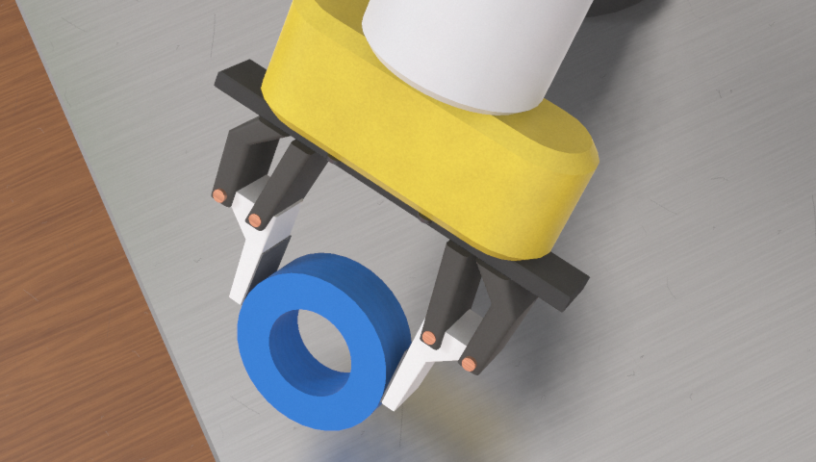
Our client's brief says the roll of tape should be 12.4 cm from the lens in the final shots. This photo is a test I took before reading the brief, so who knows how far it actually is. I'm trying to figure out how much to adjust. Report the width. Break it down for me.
Distance ≈ 43.2 cm
Endpoints: (264, 280), (381, 397)
Span in pixels = √((381 - 264)² + (397 - 280)²) = 165 px
Focal length ≈ 1300 px
Real span = distance · span in pixels / focal length = 43.2 · 165 / 1300 = 5.5 cm
